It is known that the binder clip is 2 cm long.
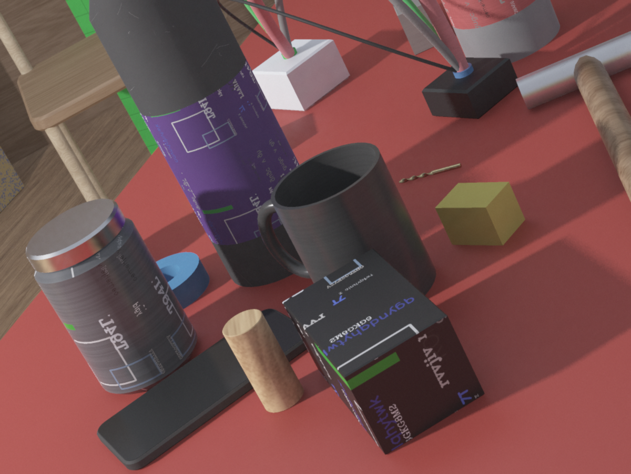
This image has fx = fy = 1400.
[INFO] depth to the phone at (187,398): 95 cm
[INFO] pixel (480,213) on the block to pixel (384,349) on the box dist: 19.4 cm
